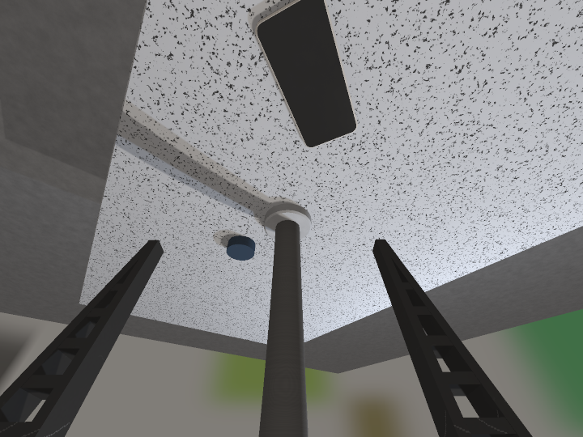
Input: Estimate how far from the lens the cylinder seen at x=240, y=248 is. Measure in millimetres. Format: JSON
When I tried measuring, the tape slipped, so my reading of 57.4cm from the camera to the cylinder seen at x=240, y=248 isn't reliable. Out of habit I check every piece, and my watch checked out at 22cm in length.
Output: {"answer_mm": 505}
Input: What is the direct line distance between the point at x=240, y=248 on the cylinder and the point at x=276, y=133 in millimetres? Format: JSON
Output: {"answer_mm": 253}
